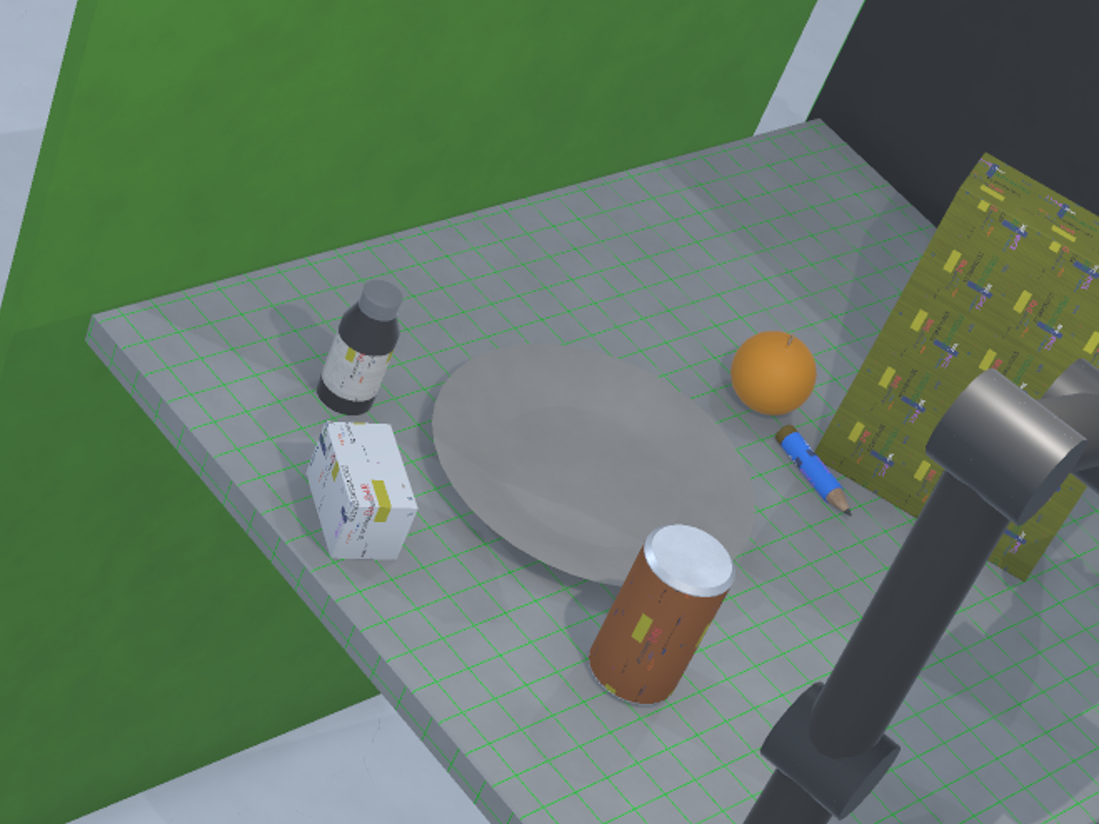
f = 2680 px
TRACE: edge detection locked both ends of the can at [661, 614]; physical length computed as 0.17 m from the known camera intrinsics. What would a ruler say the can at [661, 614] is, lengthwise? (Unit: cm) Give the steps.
True size ≈ 17.0 cm (from the question)
So the length is 17.0 cm.
